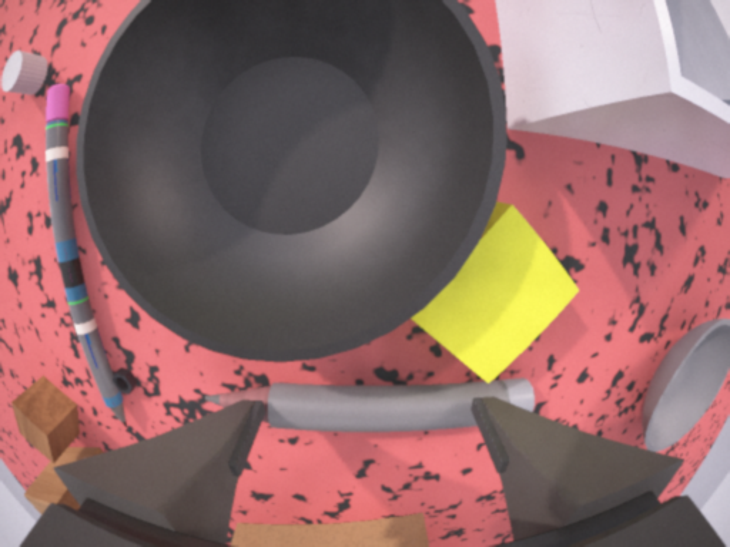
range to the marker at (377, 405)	10 cm
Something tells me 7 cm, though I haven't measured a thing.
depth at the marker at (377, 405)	10 cm
